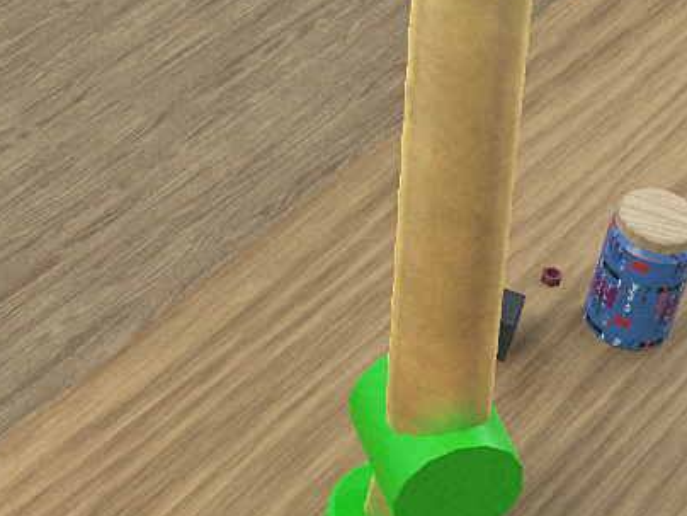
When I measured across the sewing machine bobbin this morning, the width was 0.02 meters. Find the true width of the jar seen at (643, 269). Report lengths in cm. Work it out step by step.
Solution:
Depth ≈ 234.5 cm
Endpoints: (600, 255), (685, 284)
Size in pixels = √((685 - 600)² + (284 - 255)²) = 90 px
Focal length ≈ 2840 px
Actual size = depth · size in pixels / focal length = 234.5 · 90 / 2840 = 7.4 cm
